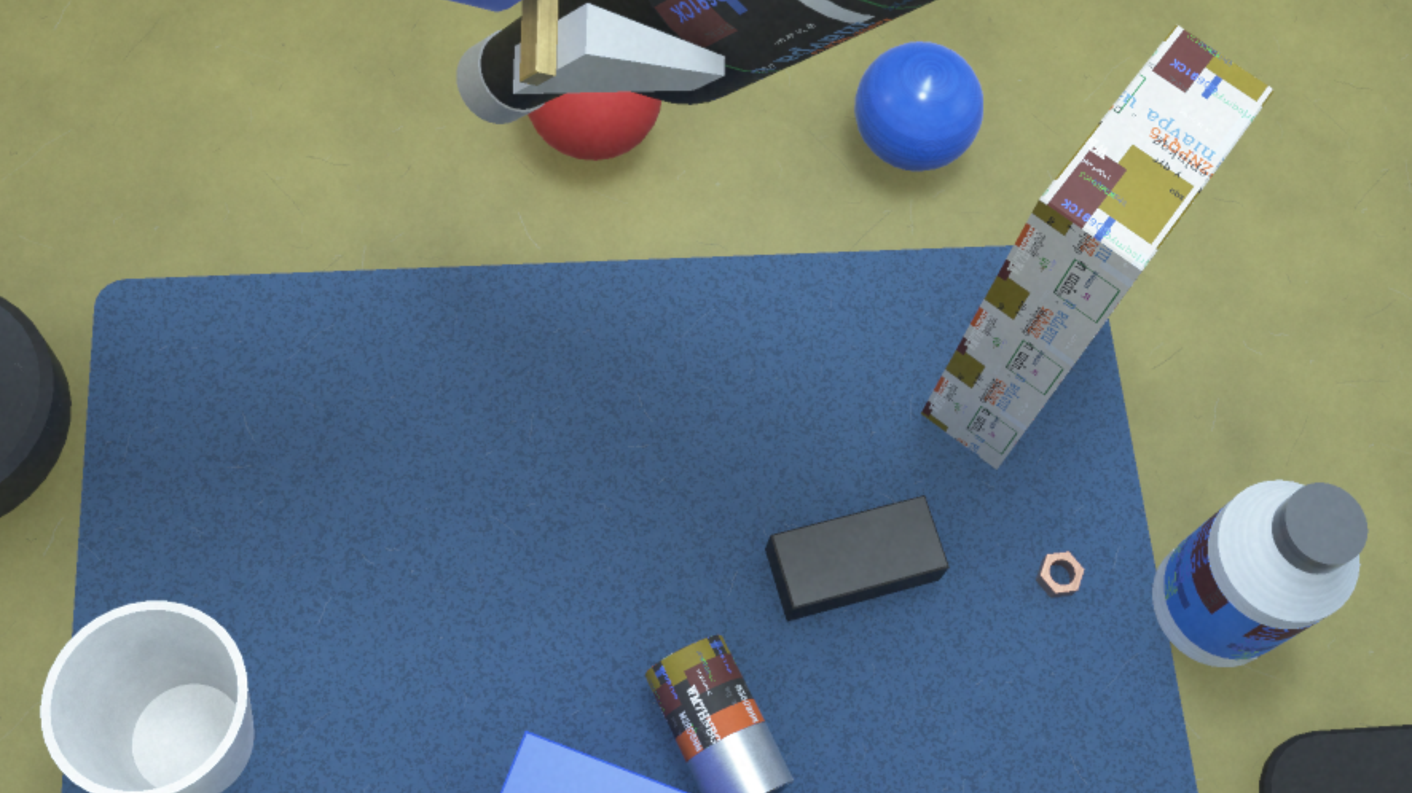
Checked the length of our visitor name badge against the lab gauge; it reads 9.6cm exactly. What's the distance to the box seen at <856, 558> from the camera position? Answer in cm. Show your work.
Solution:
Physical size ~ 6.8 cm
Edge pixels: (774, 579), (937, 535)
Size in the image = sqrt((937 - 774)**2 + (579 - 535)**2) = 169 px
Focal length ~ 1730 px
Depth = focal length * physical size / size in the image = 1730 * 6.8 / 169 = 69.6 cm
